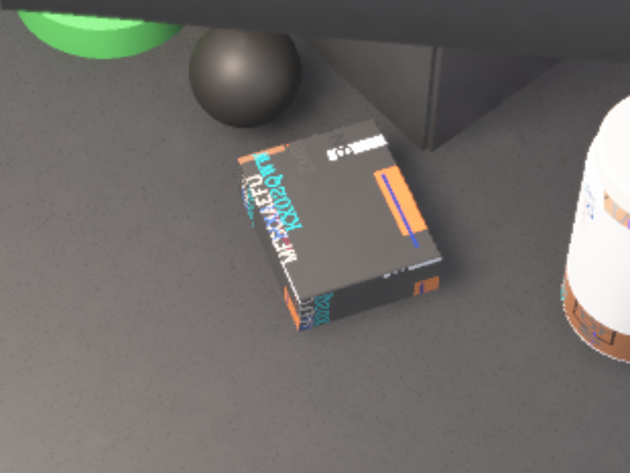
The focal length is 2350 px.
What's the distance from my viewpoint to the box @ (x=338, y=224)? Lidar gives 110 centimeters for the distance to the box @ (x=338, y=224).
110 centimeters
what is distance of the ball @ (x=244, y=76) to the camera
112.2 centimeters
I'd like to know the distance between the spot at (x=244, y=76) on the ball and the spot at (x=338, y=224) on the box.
8.7 centimeters
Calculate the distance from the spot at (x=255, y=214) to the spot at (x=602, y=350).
17.5 centimeters
